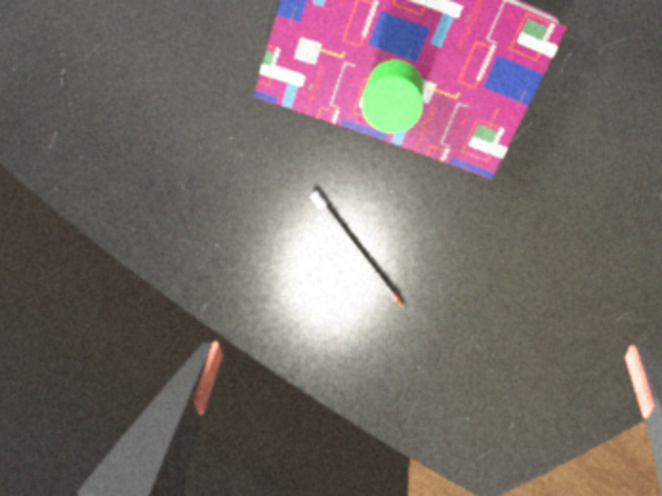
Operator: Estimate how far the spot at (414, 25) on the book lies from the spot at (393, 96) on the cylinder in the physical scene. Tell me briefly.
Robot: Approximately 54 mm.
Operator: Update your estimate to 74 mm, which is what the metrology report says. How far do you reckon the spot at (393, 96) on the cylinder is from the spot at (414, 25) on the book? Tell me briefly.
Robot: 74 mm, going by the figure you gave.
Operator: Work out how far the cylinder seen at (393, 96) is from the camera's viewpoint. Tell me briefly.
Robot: 491 mm.
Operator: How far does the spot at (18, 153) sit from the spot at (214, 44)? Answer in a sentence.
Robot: It comes to 327 mm.
